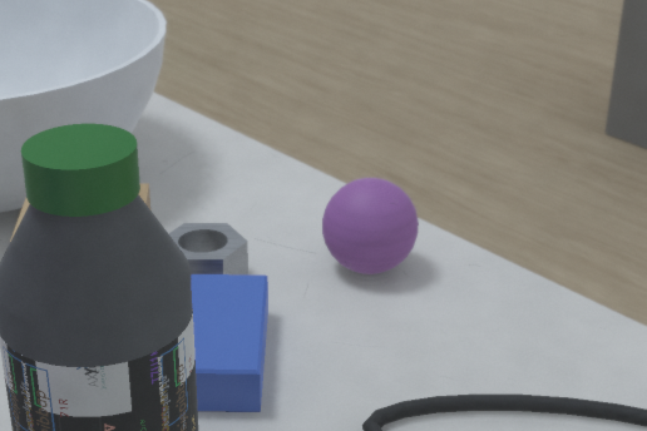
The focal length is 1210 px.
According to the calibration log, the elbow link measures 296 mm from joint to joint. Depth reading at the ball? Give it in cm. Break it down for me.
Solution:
Physical size: about 3.9 cm
Endpoints: (322, 226), (418, 226)
Size in the image = 418 - 322 = 96 px
Depth = focal length * physical size / size in the image = 1210 * 3.9 / 96 = 49.2 cm
